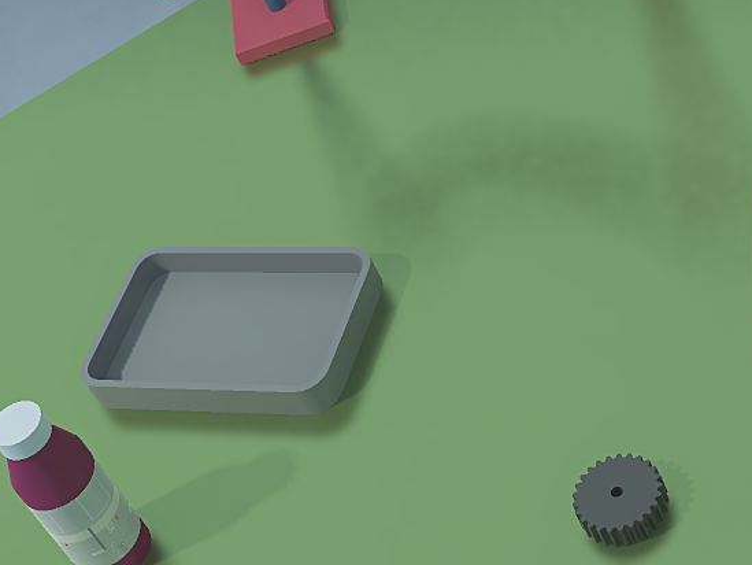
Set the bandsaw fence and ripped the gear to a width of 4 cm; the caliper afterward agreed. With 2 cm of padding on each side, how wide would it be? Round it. It works out to 8 cm.
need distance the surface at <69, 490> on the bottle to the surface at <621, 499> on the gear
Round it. Straight line: 25 cm.
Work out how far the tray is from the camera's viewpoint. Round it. The camera is 103 cm from the tray.
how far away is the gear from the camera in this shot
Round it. 87 cm.
